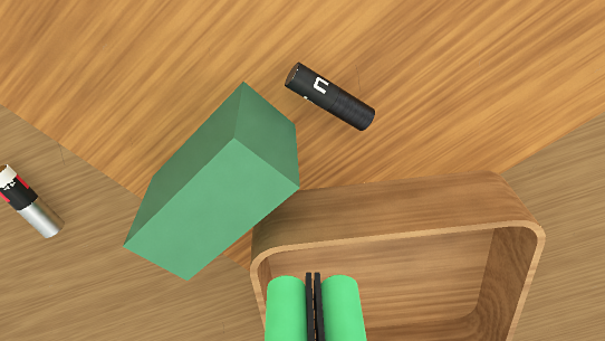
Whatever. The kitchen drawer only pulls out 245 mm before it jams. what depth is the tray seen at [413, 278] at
312 mm.

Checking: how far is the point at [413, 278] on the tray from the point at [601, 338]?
219 mm.

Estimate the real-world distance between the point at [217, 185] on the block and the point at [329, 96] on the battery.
74 mm.

